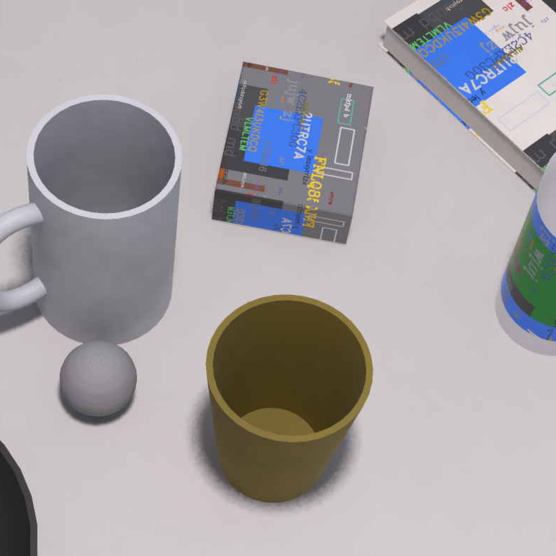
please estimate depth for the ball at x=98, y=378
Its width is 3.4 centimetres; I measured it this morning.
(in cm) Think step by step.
Real span = 3.4 cm (as stated)
Opposite edges: (60, 378), (136, 378)
Span in pixels = 136 − 60 = 76 px
Focal length ≈ 1660 px
Distance from the camera = focal length × real span / span in pixels = 1660 × 3.4 / 76 = 74.3 cm
